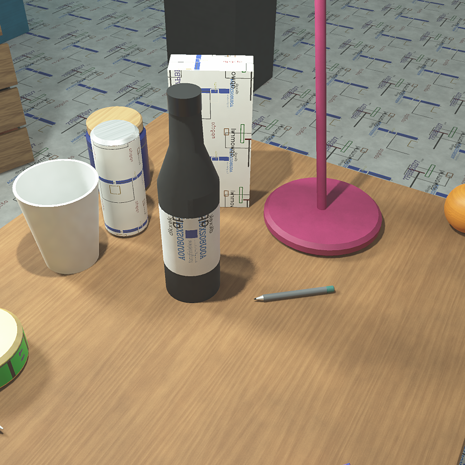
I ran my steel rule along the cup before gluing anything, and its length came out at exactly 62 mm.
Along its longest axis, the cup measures 62 mm.
